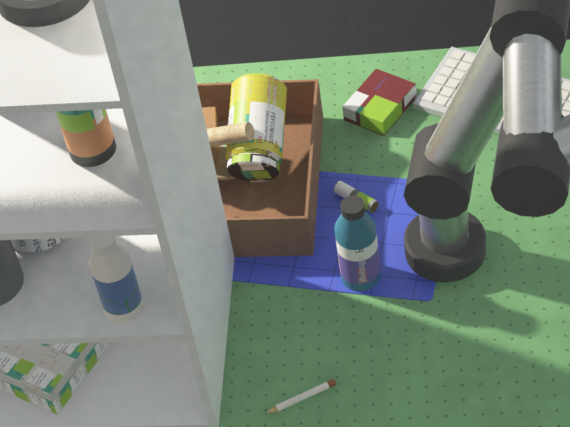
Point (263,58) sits 3.4 m from the camera.
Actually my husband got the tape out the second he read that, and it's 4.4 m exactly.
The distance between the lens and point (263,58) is 4.4 m.
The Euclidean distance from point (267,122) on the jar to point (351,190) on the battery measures 0.2 m.
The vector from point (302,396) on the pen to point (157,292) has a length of 0.3 m.
